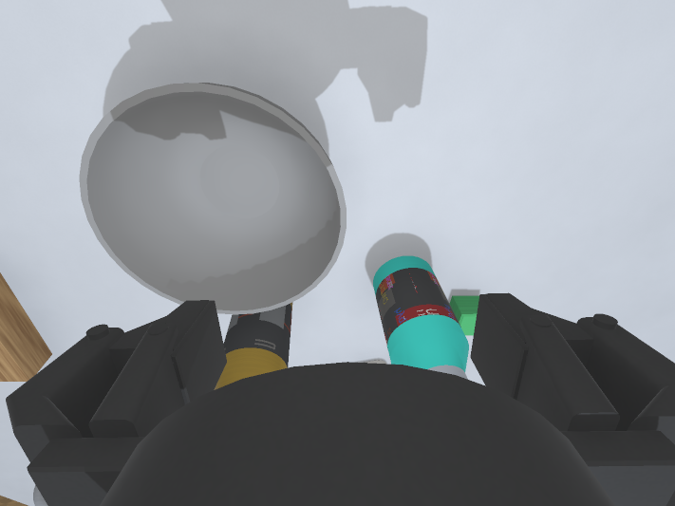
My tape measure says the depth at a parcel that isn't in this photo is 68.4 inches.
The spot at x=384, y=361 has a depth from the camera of 12.3 inches.
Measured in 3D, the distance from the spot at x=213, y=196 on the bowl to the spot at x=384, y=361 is 8.5 inches.
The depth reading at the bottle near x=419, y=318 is 7.5 inches.
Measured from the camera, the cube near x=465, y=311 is 9.9 inches away.
